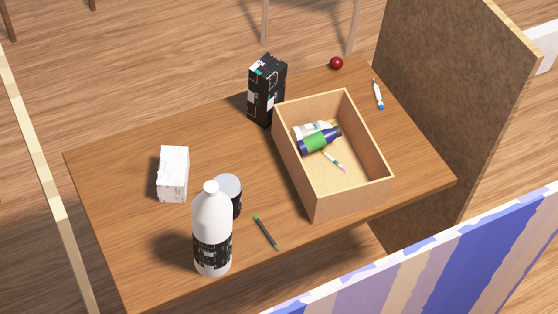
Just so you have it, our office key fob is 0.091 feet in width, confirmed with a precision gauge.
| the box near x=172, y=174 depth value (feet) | 6 |
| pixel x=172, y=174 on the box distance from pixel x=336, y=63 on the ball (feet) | 2 |
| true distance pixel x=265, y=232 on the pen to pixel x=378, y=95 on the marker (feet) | 2 |
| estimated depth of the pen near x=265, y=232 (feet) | 6 |
